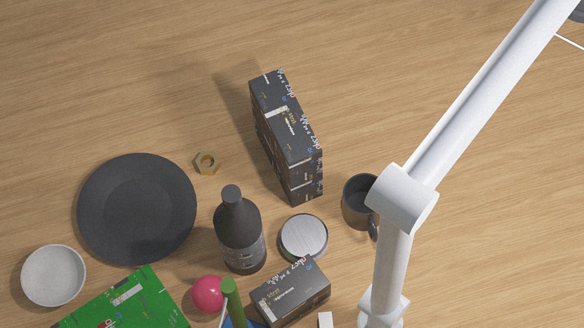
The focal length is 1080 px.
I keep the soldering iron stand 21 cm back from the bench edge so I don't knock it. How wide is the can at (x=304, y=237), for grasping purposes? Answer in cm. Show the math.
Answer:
Depth ≈ 184.3 cm
Edges: (279, 238), (328, 236)
Span in pixels = √((328 − 279)² + (238 − 236)²) = 49 px
Actual span = depth × span in pixels ÷ focal length = 184.3 × 49 ÷ 1080 = 8.4 cm
